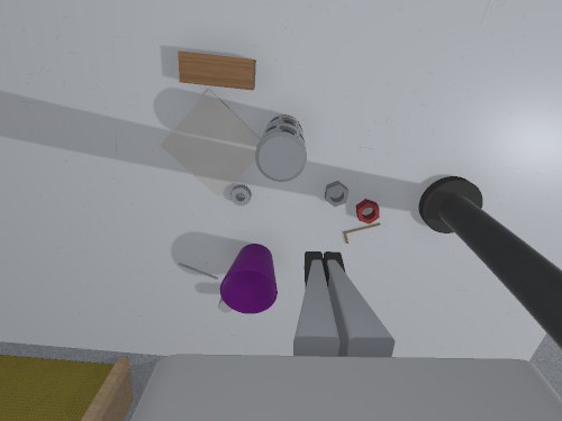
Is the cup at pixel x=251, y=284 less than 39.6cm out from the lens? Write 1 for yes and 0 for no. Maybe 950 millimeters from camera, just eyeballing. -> 0
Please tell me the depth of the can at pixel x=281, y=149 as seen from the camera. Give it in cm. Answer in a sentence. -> That's 29.8cm.
